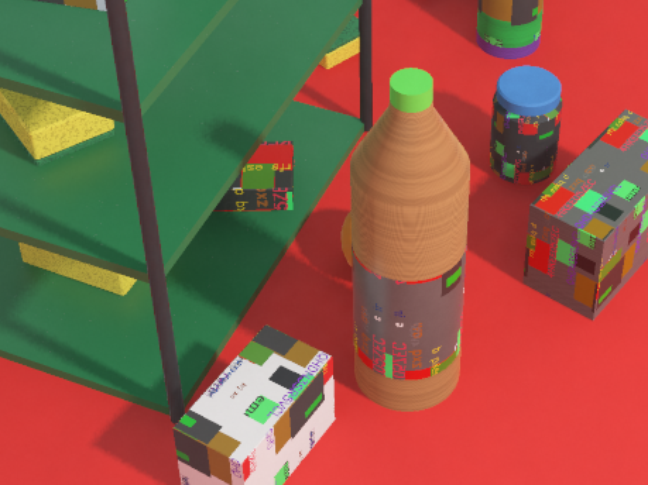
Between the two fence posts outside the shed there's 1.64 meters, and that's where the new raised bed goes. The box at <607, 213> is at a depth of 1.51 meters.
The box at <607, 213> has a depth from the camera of 1.51 meters.
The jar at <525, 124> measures 0.08 meters across.
